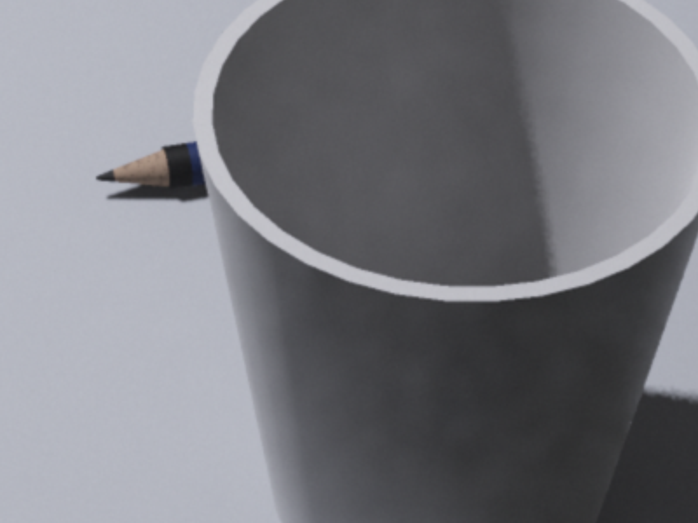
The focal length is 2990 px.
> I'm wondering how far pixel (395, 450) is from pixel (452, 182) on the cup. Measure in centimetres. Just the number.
7
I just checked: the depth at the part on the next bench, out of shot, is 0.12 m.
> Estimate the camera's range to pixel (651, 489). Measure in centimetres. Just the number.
54.4
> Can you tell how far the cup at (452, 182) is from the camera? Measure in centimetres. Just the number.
53.7
